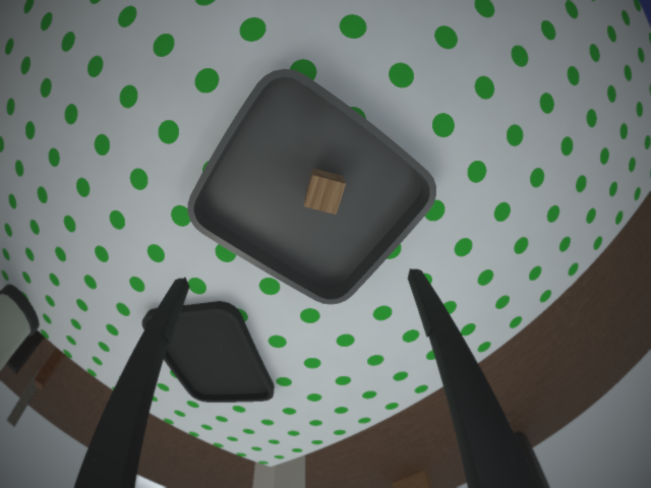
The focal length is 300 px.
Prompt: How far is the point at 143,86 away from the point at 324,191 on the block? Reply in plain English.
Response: Measured point to point, the point at 324,191 on the block and the point at 143,86 are 0.173 m apart.

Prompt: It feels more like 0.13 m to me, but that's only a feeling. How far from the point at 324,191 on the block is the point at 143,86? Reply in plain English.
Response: Between the point at 324,191 on the block and the point at 143,86, the distance is 0.173 m.

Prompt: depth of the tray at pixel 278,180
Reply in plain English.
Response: The depth of the tray at pixel 278,180 is 0.223 m.

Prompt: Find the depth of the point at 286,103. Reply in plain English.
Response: The point at 286,103 sits 0.197 m from the camera.

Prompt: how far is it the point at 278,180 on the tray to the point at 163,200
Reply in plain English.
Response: A straight line from the point at 278,180 on the tray to the point at 163,200 would be 0.105 m long.

